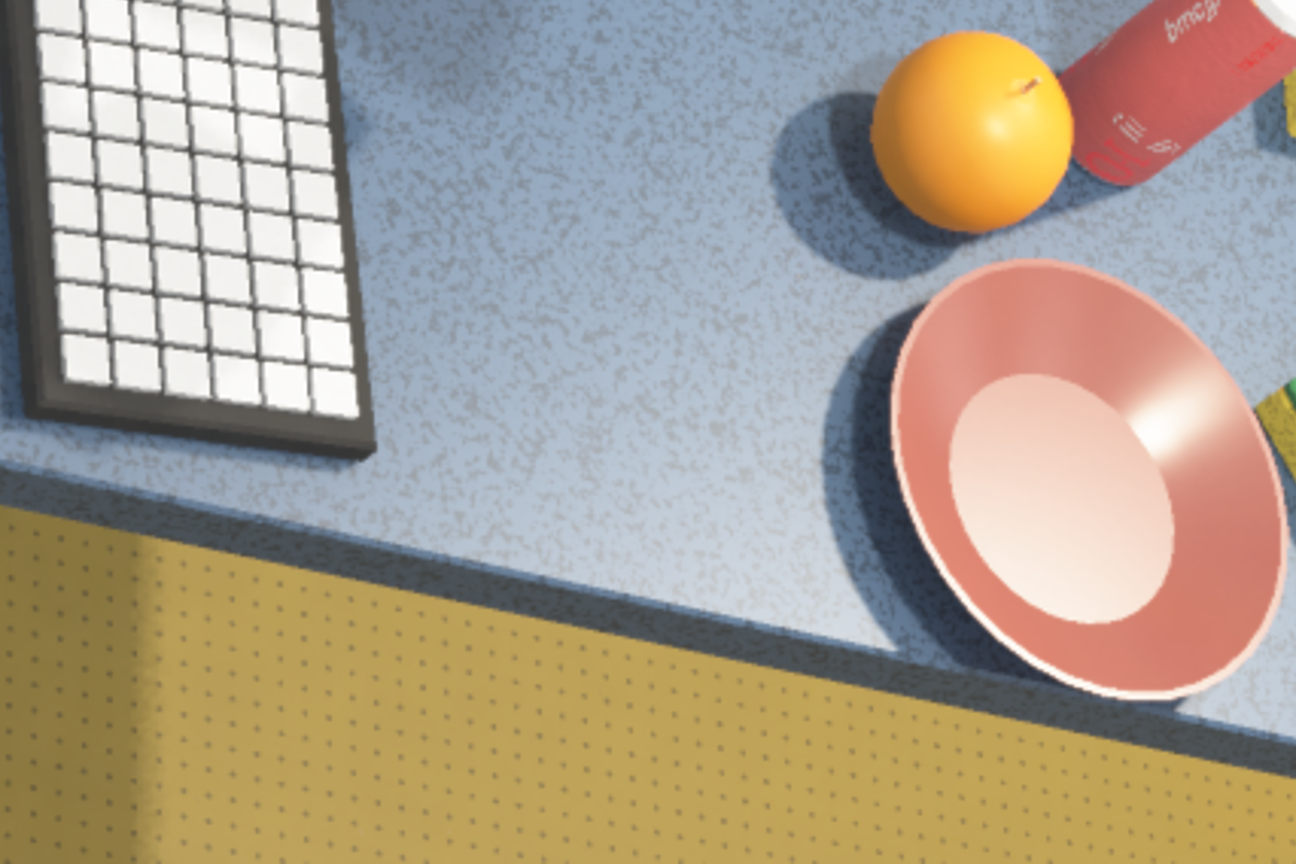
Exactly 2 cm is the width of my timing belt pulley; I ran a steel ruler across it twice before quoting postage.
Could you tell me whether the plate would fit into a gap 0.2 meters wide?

yes

